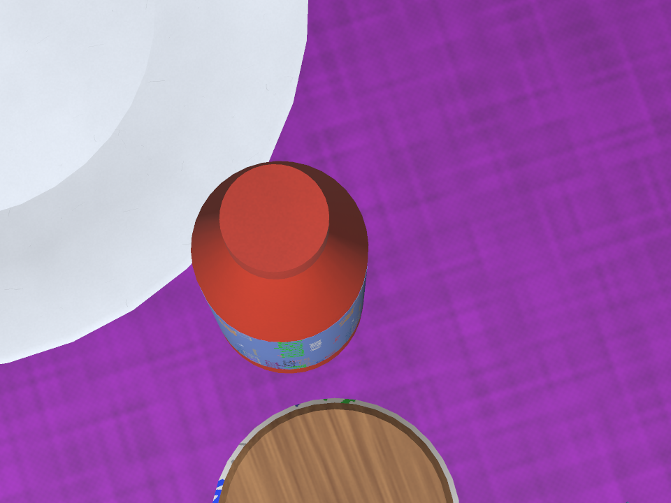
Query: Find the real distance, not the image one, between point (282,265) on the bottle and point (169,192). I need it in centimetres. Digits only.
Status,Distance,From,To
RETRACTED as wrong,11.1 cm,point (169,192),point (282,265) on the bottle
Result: 15.8
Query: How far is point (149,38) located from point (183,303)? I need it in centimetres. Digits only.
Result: 9.8
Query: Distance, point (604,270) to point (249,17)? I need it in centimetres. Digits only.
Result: 15.7
